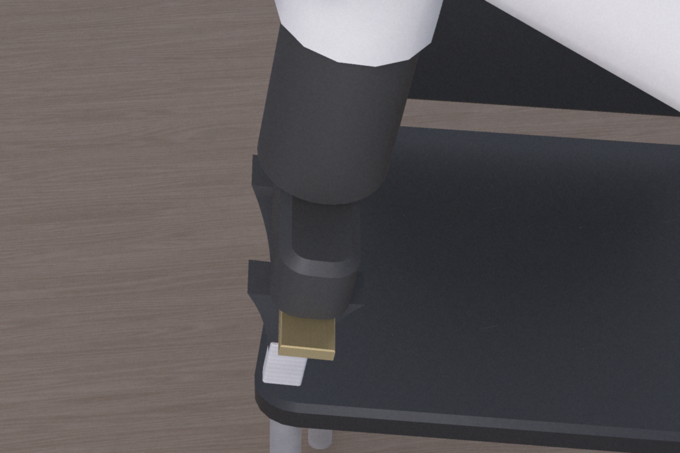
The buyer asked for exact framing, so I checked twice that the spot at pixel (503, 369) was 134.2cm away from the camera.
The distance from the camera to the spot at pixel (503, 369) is 134.2cm.
